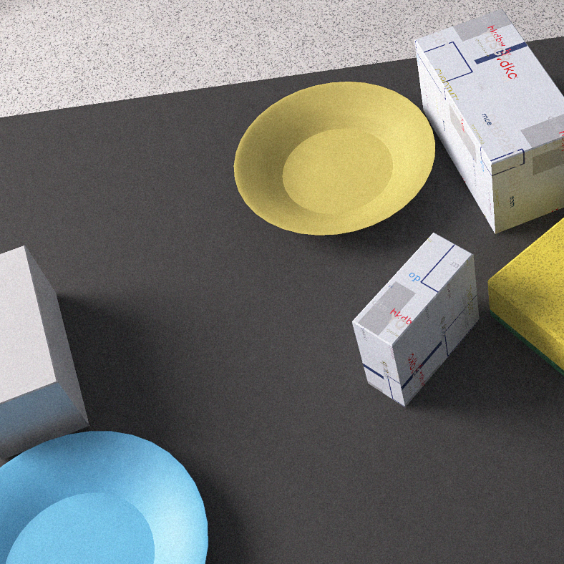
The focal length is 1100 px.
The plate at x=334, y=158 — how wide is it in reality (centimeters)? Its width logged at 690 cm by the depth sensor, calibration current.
I think there's been a mix-up: it looks like 14.6 cm, not 690 cm.
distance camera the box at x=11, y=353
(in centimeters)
67.3 cm.
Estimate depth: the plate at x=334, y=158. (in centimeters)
81 cm.
